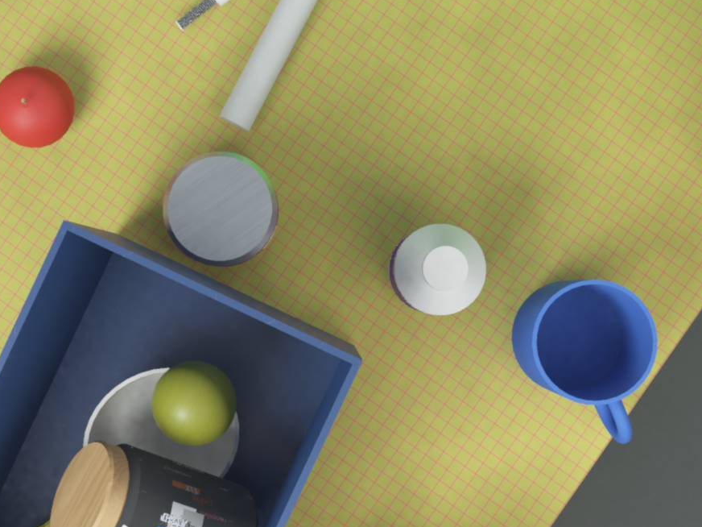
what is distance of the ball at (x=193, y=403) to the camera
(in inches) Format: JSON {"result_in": 37.5}
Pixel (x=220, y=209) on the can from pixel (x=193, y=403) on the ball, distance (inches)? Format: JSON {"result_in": 6.4}
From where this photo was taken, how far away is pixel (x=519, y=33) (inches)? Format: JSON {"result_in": 42.7}
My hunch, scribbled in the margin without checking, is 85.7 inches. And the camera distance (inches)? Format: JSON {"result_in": 42.7}
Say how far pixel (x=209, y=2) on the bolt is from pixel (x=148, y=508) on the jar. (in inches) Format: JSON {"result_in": 15.3}
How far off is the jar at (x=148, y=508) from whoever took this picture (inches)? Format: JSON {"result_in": 36}
